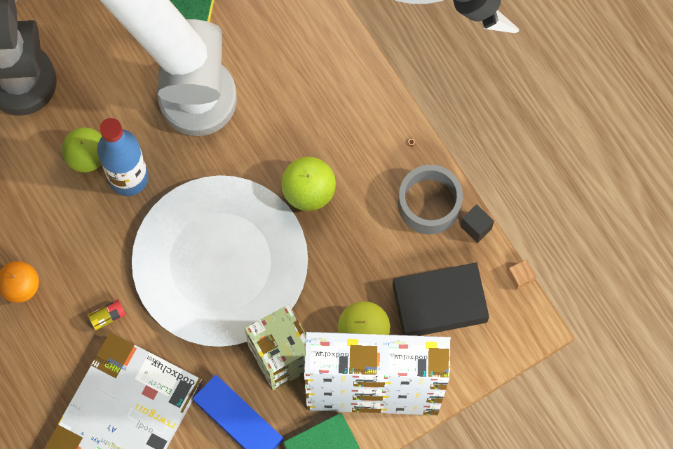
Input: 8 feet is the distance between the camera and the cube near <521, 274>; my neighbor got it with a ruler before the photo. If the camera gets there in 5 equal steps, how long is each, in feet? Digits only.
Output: 1.6
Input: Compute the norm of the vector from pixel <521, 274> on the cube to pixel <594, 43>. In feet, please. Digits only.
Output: 3.3
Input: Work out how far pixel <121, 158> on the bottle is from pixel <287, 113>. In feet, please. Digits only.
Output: 0.9
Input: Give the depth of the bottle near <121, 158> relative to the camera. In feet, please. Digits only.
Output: 7.7
